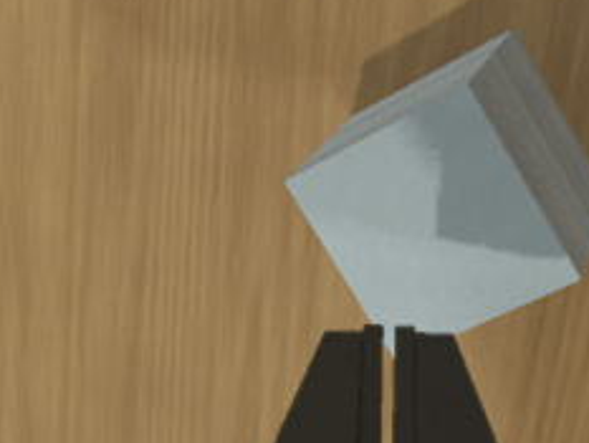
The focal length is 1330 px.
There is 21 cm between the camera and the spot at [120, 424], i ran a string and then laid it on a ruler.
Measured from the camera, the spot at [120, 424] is 21 cm away.
